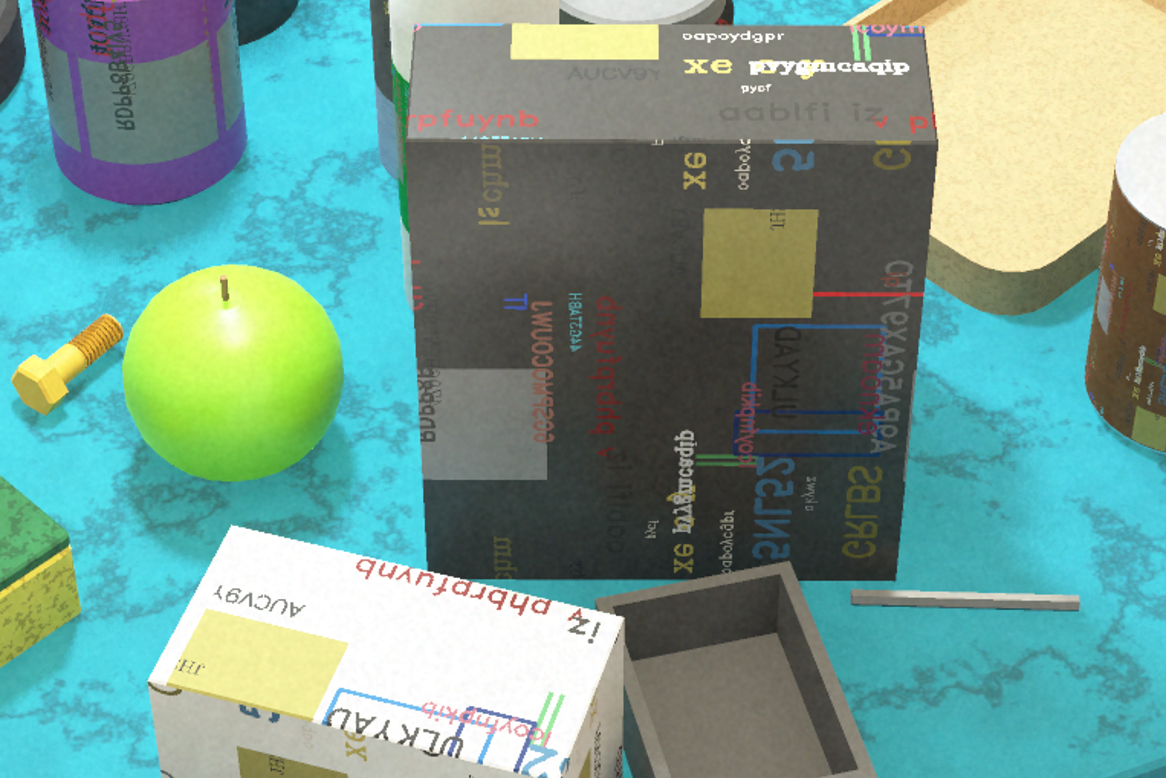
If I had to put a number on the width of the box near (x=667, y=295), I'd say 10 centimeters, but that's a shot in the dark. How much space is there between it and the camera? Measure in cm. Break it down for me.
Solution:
Real span: about 16.1 cm
Opposite edges: (412, 301), (921, 303)
Apparent span = sqrt((921 - 412)^2 + (303 - 301)^2) = 509 px
Focal length: about 3050 px
Distance = focal length * real span / apparent span = 3050 * 16.1 / 509 = 96.5 cm
